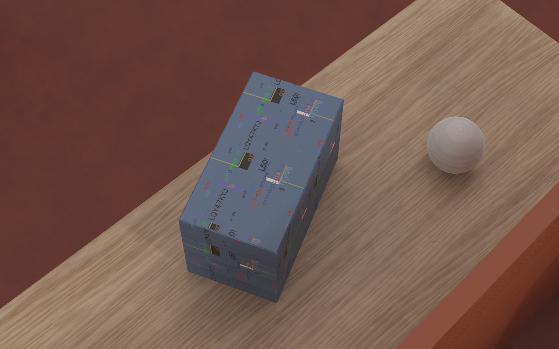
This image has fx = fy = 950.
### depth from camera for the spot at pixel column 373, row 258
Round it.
64 cm

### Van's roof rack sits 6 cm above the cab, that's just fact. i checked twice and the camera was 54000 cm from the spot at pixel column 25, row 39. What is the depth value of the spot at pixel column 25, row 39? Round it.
That 54000 cm doesn't fit this picture. I'd estimate 175 cm.

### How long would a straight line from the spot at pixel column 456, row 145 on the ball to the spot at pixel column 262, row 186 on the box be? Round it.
15 cm

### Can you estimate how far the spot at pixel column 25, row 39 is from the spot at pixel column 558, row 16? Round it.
99 cm

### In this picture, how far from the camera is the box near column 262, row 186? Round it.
58 cm

